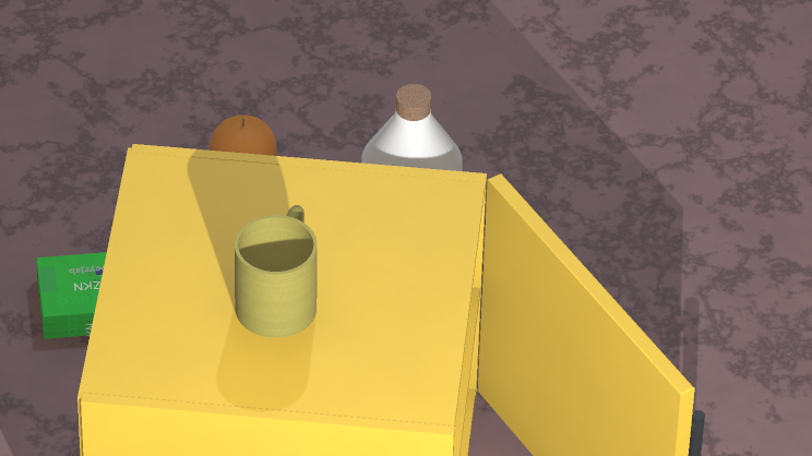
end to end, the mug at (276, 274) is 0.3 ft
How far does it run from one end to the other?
0.3 ft

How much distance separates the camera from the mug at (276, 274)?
About 11.3 ft

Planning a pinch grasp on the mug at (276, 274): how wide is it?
About 0.2 ft

